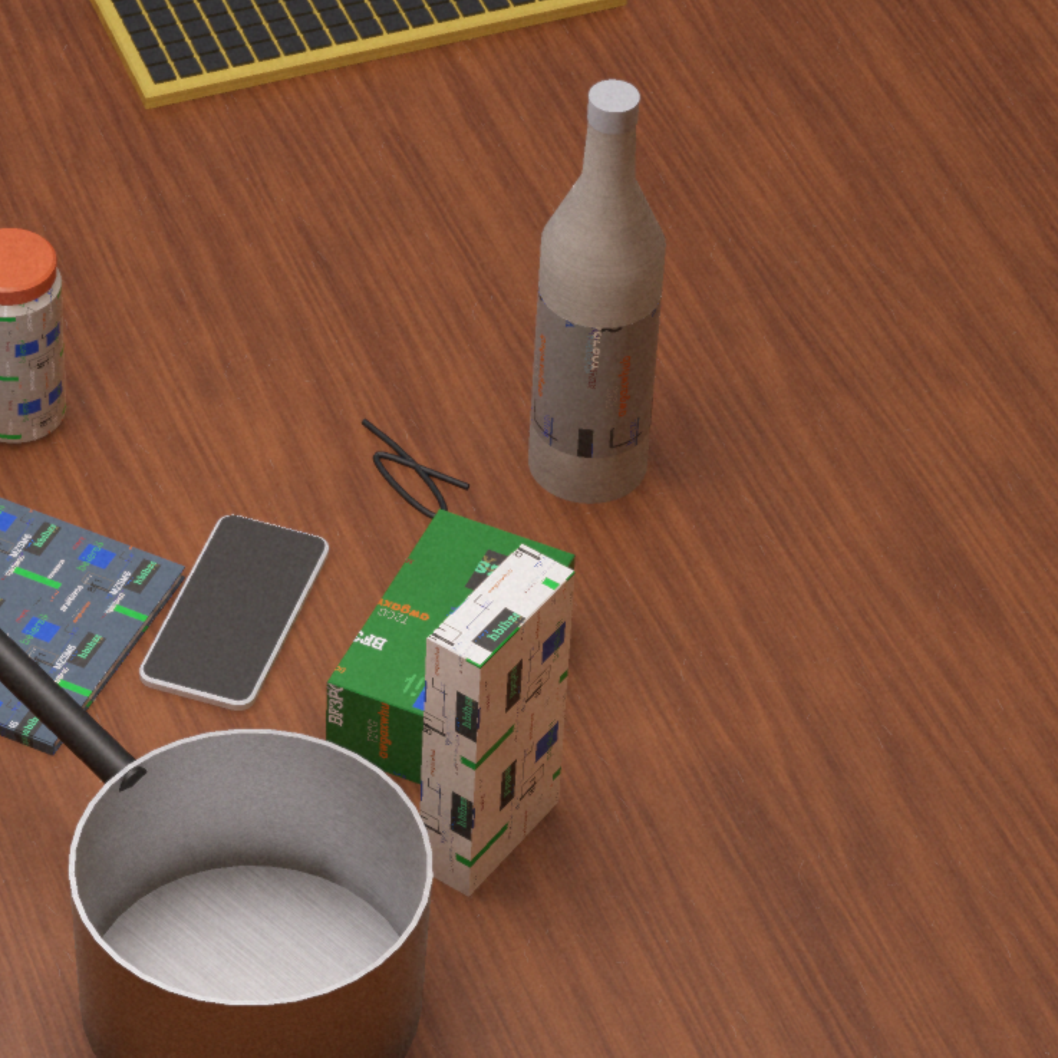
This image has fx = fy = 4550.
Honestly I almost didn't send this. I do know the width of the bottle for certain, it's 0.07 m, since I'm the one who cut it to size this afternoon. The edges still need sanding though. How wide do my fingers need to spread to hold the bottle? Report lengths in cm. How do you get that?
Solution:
Real size ≈ 7.0 cm (your figure)
So the width is 7.0 cm.
